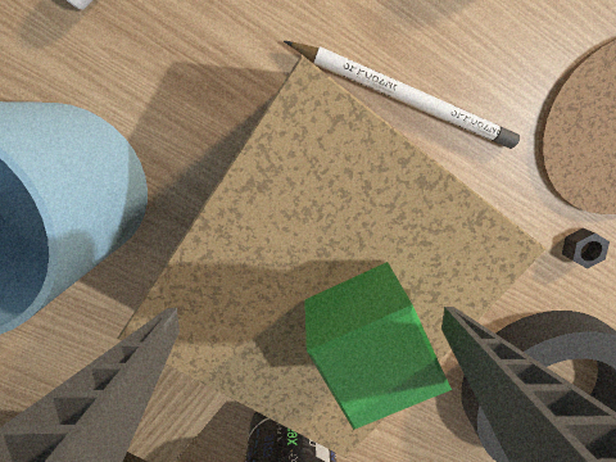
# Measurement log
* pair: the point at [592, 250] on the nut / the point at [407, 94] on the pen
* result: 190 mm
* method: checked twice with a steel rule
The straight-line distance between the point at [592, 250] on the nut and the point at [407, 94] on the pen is 190 mm.
